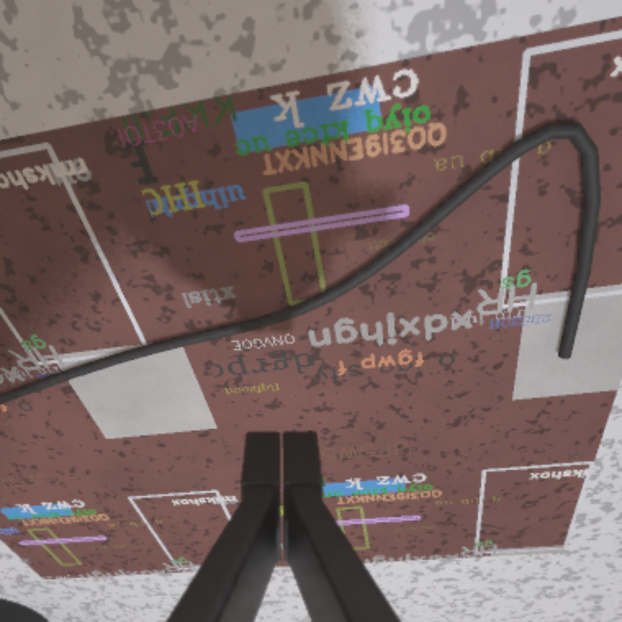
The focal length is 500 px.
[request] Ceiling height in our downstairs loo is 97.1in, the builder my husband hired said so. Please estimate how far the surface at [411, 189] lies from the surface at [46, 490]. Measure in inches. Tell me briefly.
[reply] My estimate is 9.7in.
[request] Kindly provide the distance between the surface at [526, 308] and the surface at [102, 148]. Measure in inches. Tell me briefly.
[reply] About 6.2in.
